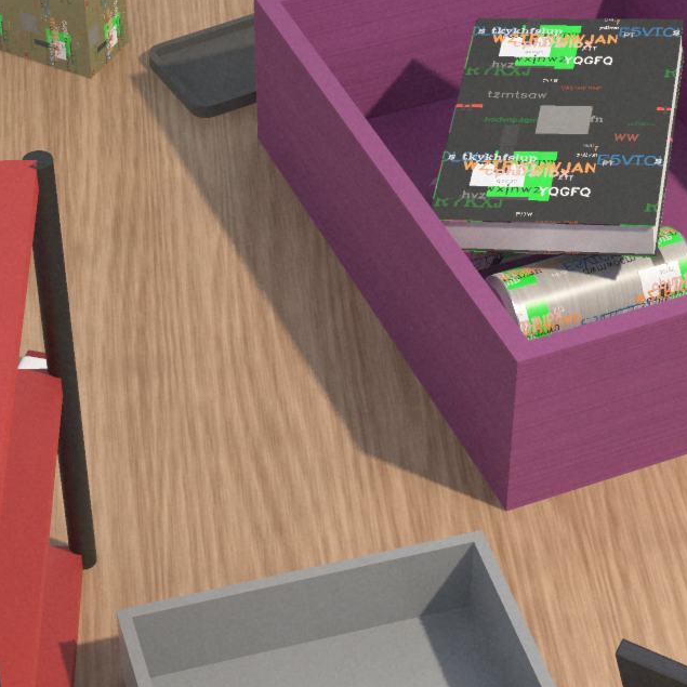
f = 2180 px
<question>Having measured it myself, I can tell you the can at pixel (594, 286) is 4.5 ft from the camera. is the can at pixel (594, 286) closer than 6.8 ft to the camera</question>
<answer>Yes.</answer>
